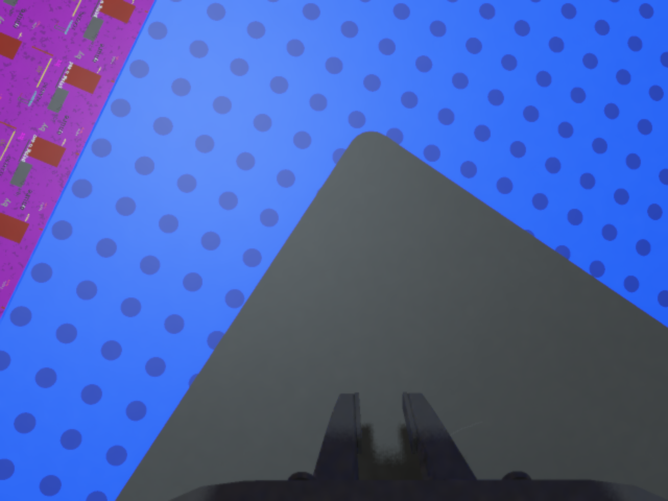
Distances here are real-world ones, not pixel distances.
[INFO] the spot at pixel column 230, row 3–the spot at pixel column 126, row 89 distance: 62 mm
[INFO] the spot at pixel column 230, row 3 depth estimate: 198 mm
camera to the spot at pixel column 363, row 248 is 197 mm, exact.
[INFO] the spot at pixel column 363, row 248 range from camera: 197 mm
